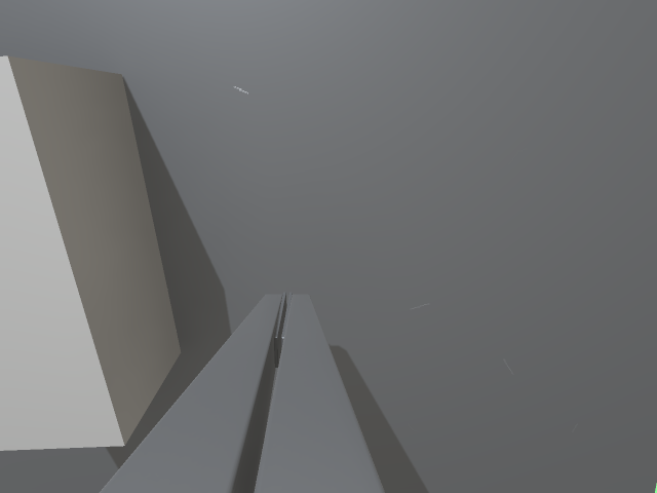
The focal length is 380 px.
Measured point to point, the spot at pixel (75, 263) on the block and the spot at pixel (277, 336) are 4.9 centimetres apart.
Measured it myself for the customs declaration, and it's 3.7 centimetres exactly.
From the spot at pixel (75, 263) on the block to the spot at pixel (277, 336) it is 3.7 centimetres.
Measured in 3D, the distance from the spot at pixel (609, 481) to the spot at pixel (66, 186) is 17.2 centimetres.
